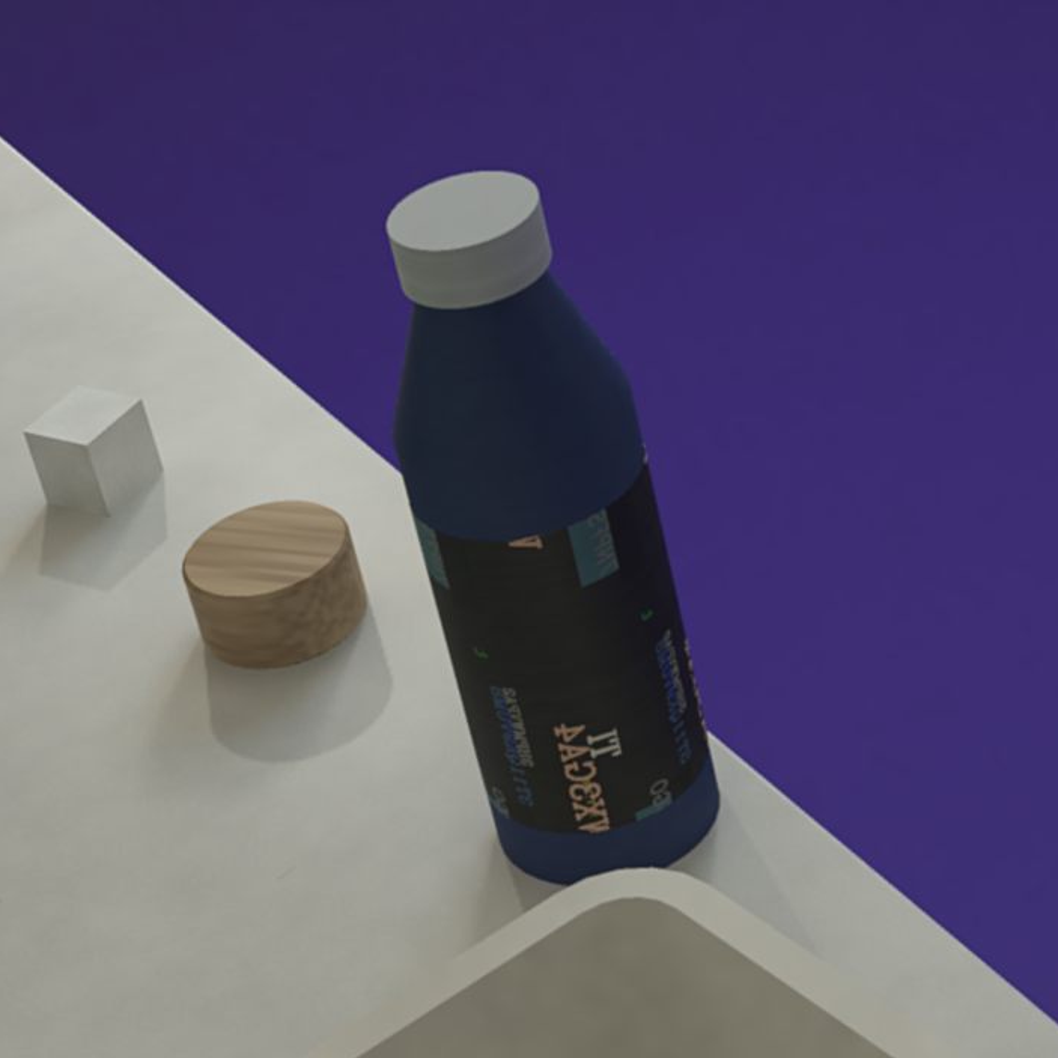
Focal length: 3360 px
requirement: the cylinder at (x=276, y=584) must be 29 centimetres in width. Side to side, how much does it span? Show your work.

Distance ~ 80.6 cm
Edges: (193, 608), (356, 561)
Apparent size = sqrt((356 - 193)**2 + (608 - 561)**2) = 170 px
Physical size = distance * apparent size / focal length = 80.6 * 170 / 3360 = 4.1 cm
